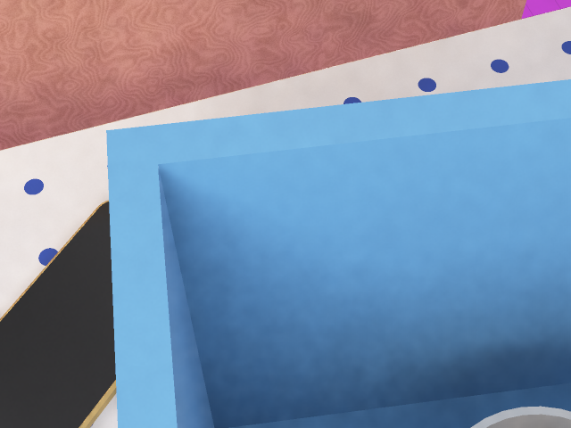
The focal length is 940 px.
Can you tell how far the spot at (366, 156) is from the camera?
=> 26.9cm
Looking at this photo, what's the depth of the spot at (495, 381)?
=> 43.8cm
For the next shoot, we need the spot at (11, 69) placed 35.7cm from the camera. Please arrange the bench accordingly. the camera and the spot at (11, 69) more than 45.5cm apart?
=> yes
